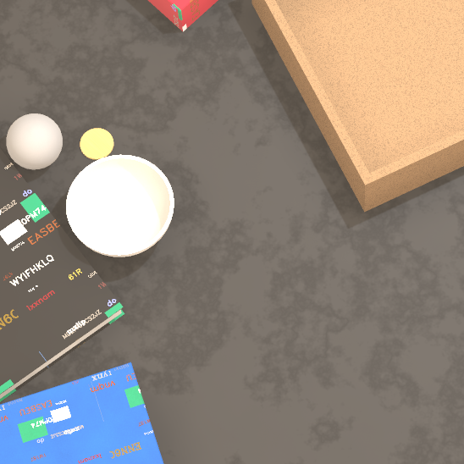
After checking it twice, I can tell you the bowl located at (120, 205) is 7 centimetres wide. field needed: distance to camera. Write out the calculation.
Real size = 7.0 cm (as stated)
Opposite edges: (82, 243), (157, 168)
Apparent size = sqrt((157 - 82)^2 + (243 - 168)^2) = 106 px
Focal length: about 2540 px
Depth = focal length * real size / apparent size = 2540 * 7.0 / 106 = 167.7 cm
